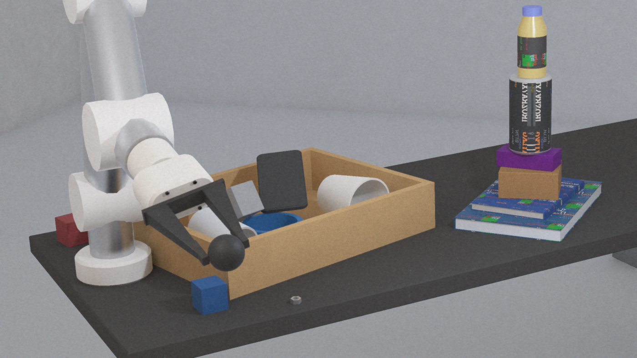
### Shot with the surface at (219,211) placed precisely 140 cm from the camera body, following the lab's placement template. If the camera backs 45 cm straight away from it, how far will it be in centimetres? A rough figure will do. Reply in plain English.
That would be 185 cm.

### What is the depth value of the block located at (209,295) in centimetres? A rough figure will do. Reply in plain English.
That's 170 cm.

